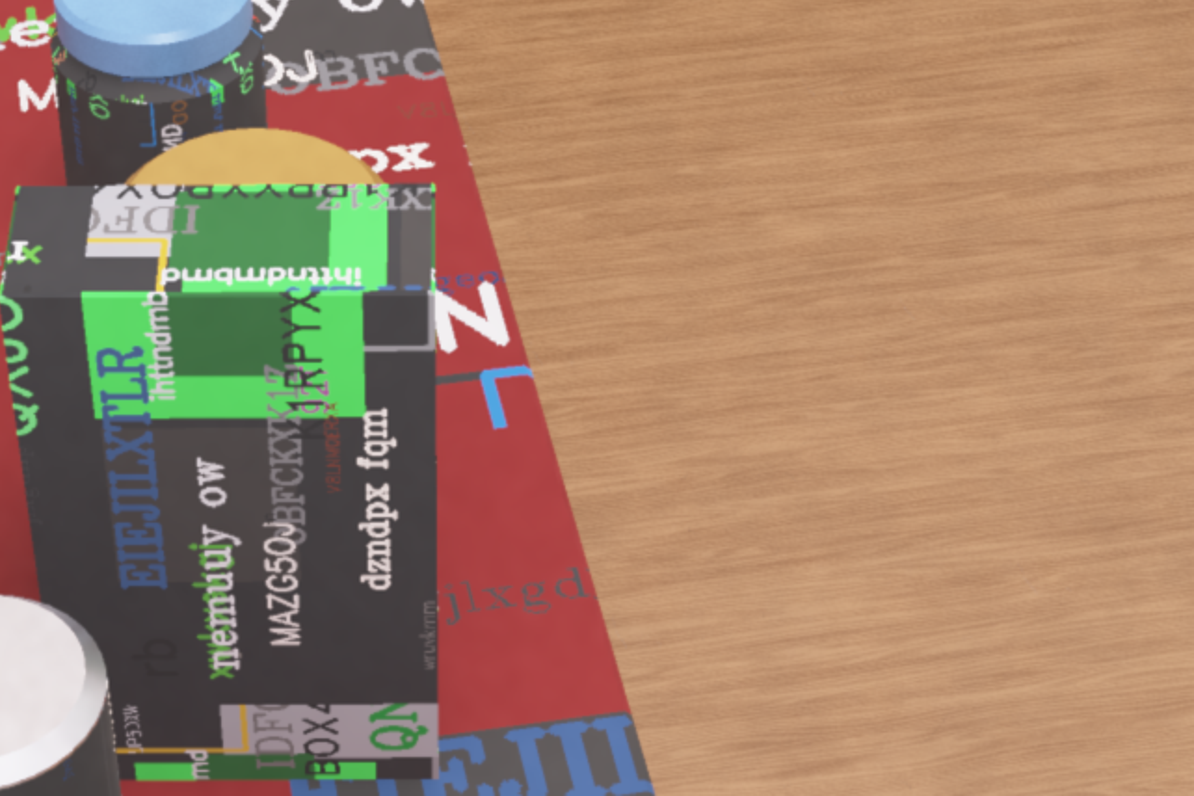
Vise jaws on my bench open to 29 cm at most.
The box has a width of 9.5 cm.
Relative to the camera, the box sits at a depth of 66.8 cm.
